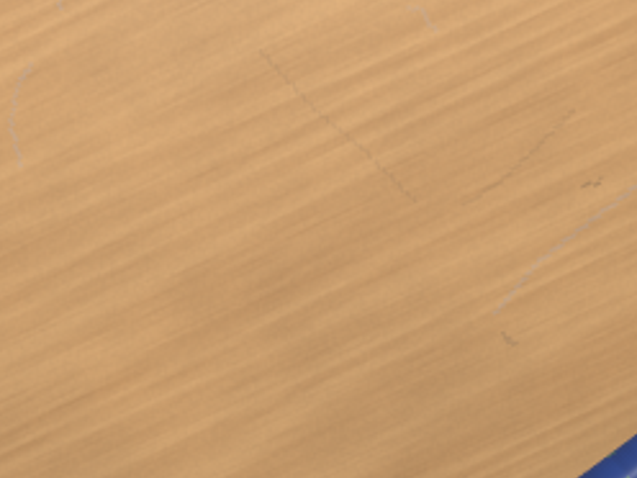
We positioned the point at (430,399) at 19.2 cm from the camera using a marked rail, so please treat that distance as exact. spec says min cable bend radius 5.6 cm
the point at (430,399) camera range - 19.2 cm
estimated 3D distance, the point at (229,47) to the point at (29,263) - 6.1 cm
